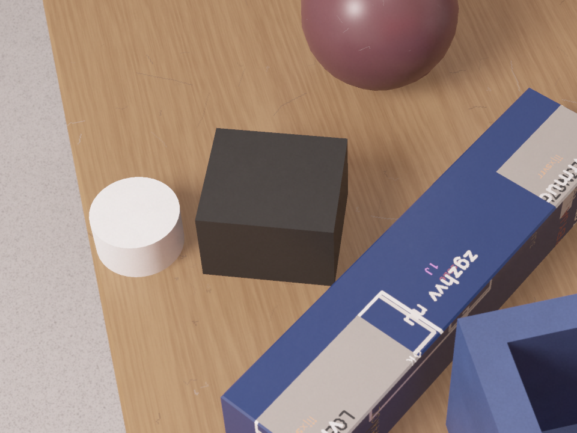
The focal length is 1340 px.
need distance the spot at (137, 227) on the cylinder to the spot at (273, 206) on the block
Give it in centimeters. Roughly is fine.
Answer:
Measured point to point, the spot at (137, 227) on the cylinder and the spot at (273, 206) on the block are 6 cm apart.
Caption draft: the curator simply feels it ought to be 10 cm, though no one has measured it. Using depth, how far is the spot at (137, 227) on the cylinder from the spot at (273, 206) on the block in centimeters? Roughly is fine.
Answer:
In the real scene, the spot at (137, 227) on the cylinder and the spot at (273, 206) on the block are separated by 6 cm, point to point.
